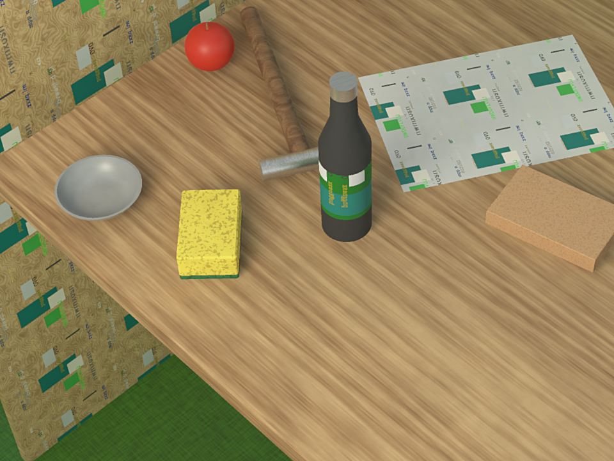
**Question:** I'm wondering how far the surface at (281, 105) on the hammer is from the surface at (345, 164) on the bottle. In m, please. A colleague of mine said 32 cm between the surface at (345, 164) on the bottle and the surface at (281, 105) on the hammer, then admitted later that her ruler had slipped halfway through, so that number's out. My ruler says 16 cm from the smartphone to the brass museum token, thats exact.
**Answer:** 0.25

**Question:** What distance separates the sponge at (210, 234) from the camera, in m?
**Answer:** 1.61

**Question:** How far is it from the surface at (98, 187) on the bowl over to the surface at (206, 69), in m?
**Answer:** 0.23

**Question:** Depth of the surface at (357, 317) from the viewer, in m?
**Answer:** 1.57

